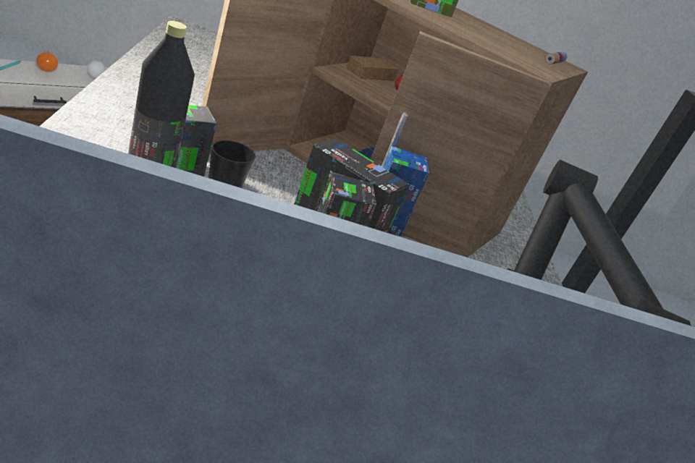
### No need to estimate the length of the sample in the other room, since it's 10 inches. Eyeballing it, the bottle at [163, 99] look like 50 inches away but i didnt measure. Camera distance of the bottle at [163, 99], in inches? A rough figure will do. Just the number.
42

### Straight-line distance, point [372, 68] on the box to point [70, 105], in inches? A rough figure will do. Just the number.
26

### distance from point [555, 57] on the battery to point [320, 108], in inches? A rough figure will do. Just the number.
22

